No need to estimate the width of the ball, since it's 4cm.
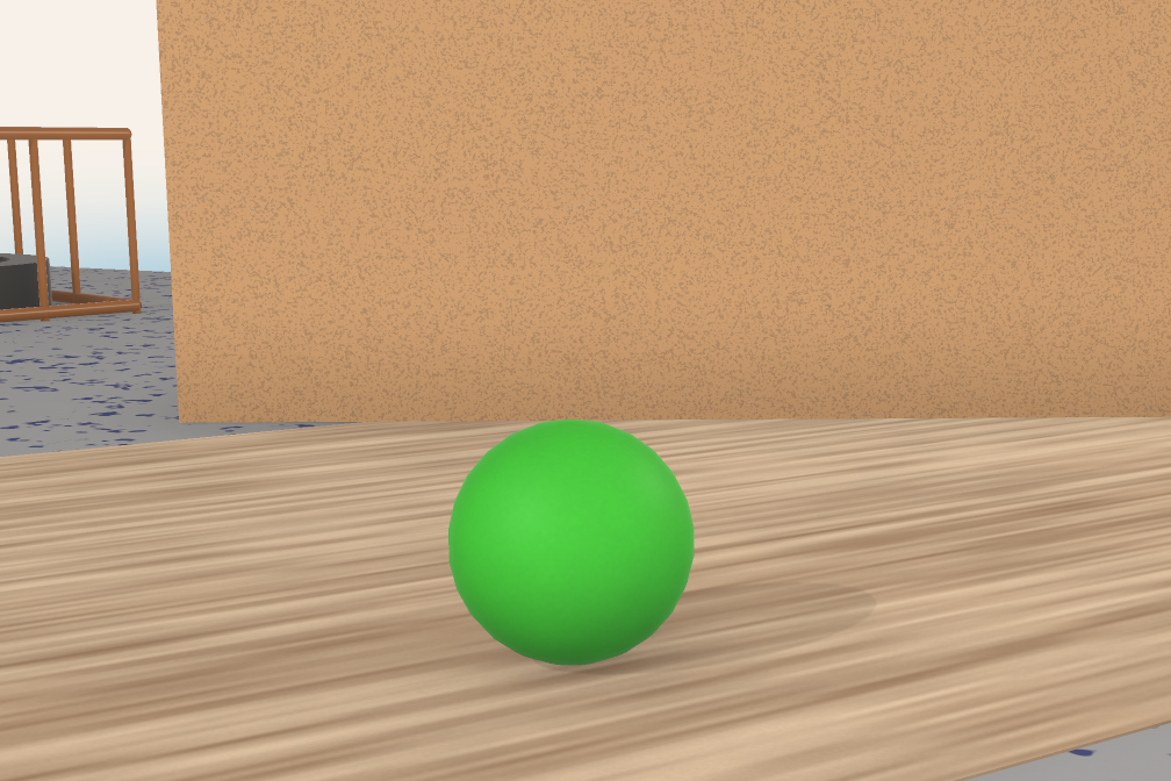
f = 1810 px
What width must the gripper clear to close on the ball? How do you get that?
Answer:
Physical size = 4.0 cm (your figure)
So the width is 4.0 cm.
